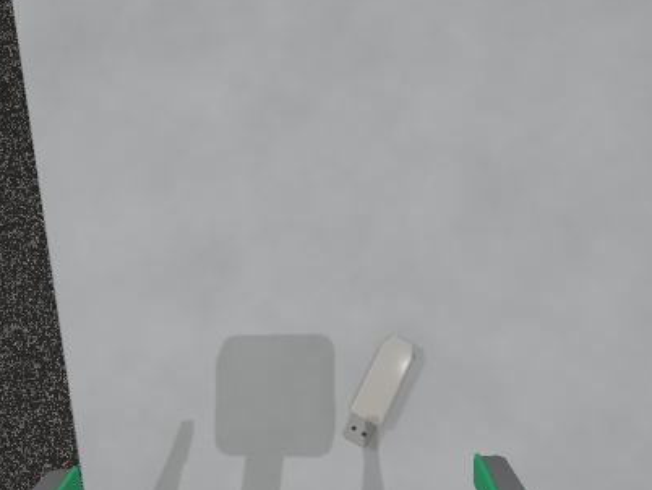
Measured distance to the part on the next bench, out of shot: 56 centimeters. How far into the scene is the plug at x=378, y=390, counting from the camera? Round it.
around 27 centimeters

